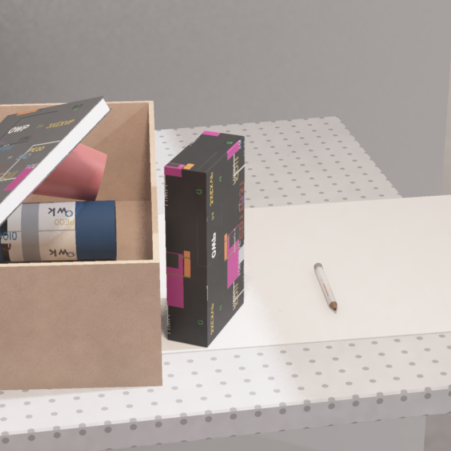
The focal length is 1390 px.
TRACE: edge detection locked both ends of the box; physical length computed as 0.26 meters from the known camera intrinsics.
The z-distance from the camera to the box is 1.62 meters.
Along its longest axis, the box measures 0.26 meters.
